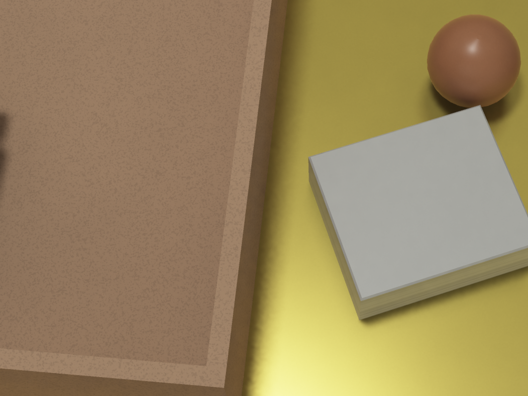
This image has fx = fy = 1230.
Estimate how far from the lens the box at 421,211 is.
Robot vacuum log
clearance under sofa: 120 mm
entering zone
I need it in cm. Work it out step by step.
Actual size: about 8.4 cm
Edge pixels: (330, 239), (513, 180)
Size in pixels = sqrt((513 - 330)^2 + (239 - 180)^2) = 192 px
Depth = focal length * actual size / size in pixels = 1230 * 8.4 / 192 = 53.8 cm
